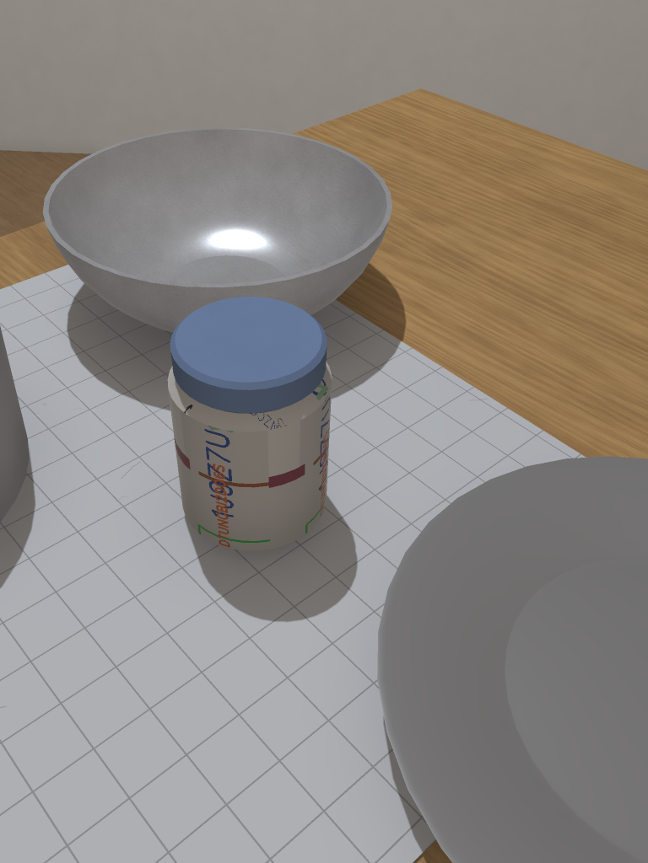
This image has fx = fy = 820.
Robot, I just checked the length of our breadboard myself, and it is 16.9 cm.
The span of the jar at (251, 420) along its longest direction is 10.7 cm.
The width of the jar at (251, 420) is 6.3 cm.
